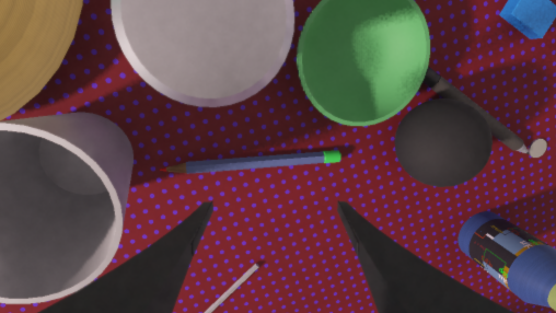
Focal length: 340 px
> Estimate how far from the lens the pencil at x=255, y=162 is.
26.4cm
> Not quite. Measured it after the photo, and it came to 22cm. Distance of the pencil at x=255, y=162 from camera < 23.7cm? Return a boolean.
true
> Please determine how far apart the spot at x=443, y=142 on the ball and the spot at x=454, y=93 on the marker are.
5.7cm
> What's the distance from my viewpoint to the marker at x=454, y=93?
22.9cm
